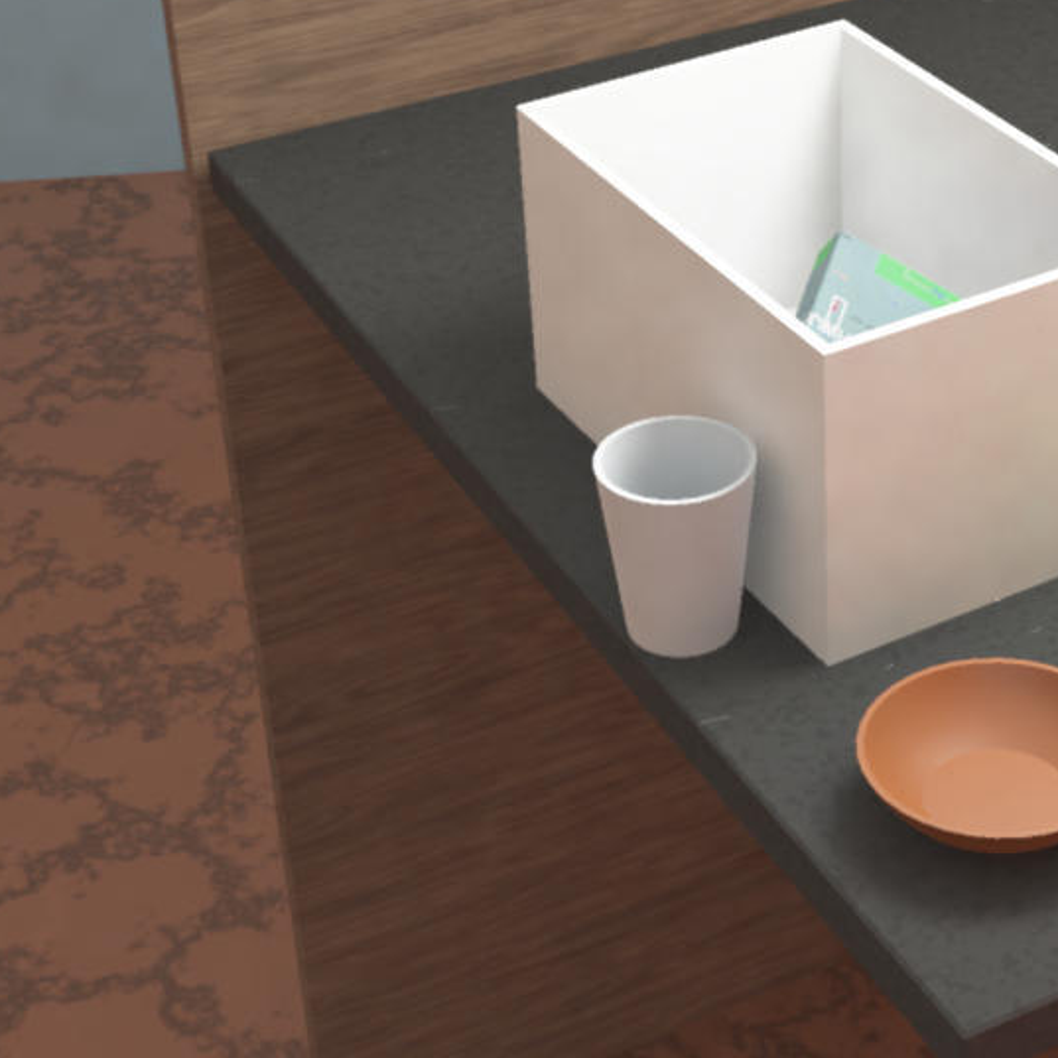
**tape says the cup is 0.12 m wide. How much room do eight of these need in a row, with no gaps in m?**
0.96 m.

